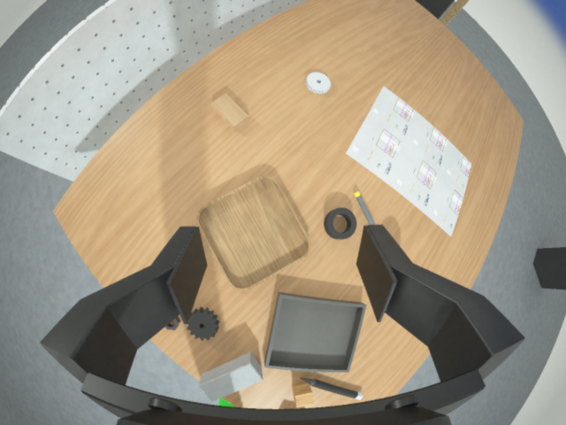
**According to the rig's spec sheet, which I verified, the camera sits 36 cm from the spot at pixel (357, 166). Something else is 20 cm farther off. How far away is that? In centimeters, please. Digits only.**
56

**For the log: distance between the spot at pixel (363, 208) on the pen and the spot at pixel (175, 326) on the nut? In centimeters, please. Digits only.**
31.9

